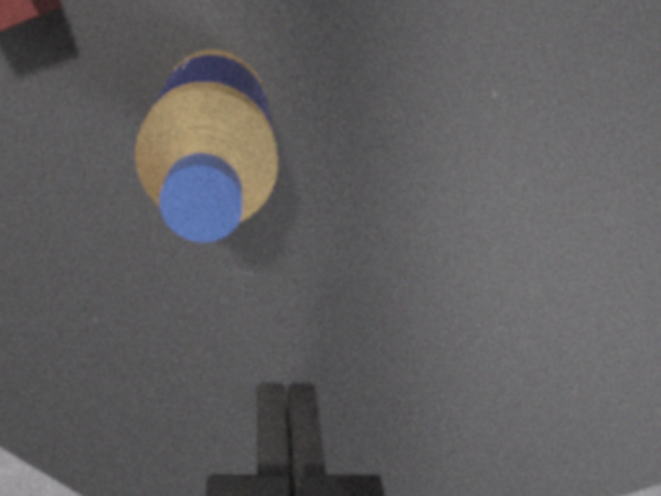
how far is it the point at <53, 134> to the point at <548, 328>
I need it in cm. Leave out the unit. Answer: 40.9
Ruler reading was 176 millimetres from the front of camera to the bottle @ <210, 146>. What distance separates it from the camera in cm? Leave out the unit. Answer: 17.6
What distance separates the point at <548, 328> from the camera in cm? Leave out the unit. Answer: 42.2
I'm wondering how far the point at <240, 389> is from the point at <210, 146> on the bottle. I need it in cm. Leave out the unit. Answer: 28.6
